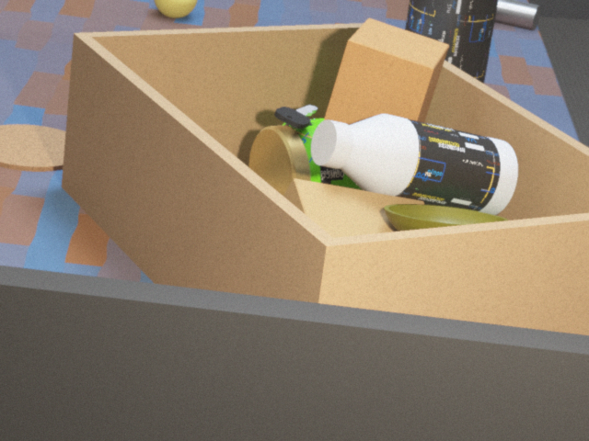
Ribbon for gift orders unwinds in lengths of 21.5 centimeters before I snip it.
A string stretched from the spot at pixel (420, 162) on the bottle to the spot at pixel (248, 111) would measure 24.2 centimeters.
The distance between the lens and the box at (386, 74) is 125.5 centimeters.
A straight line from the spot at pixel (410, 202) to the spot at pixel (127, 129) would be 20 centimeters long.
